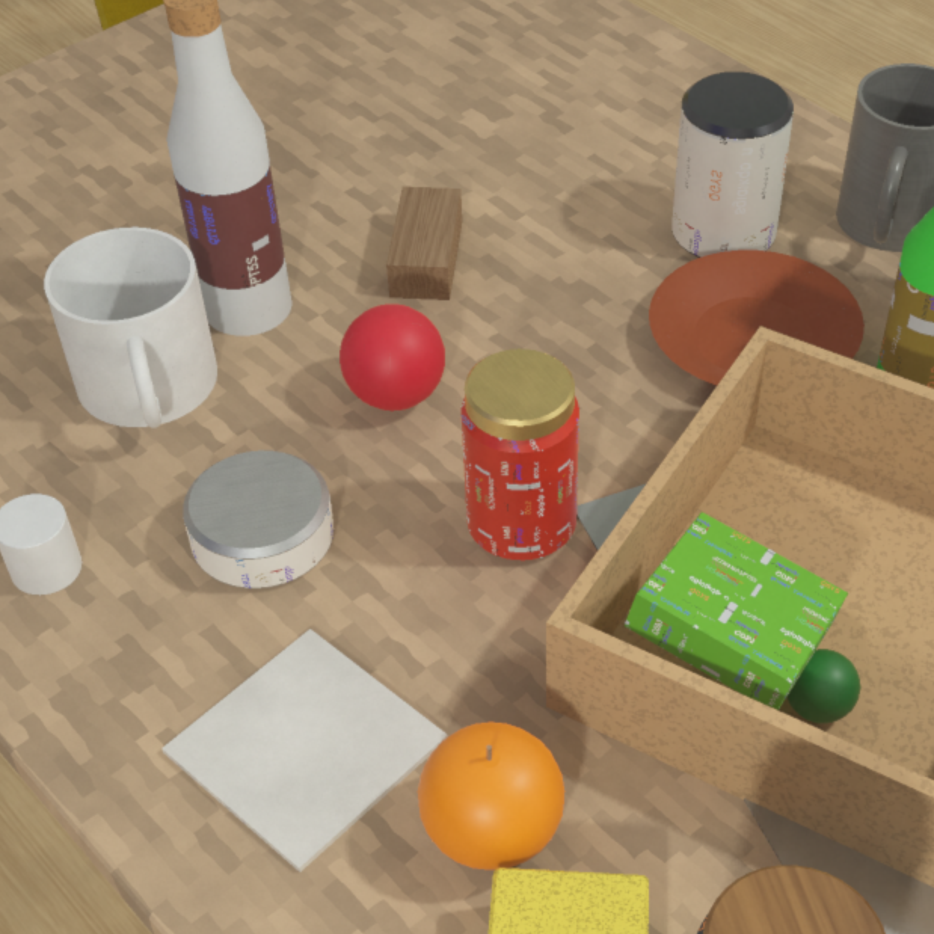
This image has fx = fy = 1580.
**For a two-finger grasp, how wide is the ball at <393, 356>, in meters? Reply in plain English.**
In reality, the ball at <393, 356> is 0.064 m wide.

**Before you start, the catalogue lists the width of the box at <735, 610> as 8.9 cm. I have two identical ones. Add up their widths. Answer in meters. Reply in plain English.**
That would be 0.178 m.

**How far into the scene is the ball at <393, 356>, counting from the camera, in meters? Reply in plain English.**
The z-distance from the camera to the ball at <393, 356> is 0.961 m.

